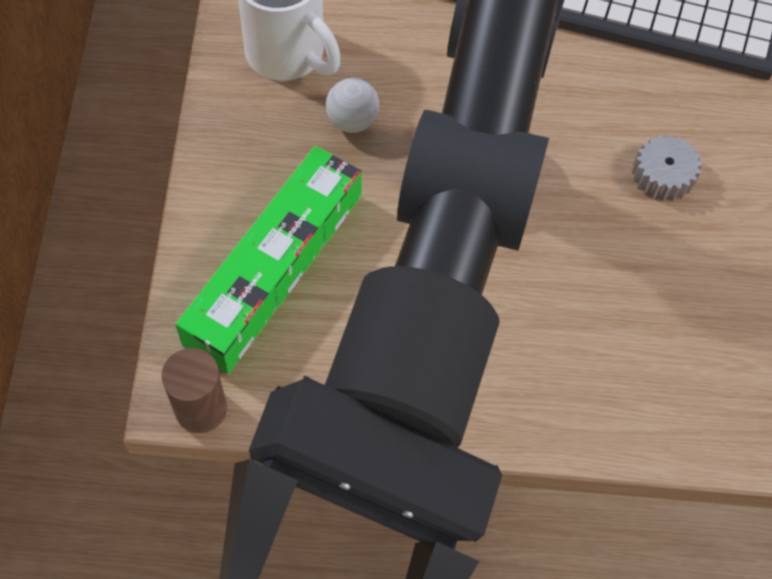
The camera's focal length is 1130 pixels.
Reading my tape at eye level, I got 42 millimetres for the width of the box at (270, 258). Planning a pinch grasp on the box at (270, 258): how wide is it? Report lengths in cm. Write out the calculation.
Actual span = 4.2 cm (as stated)
Answer: 4.2 cm
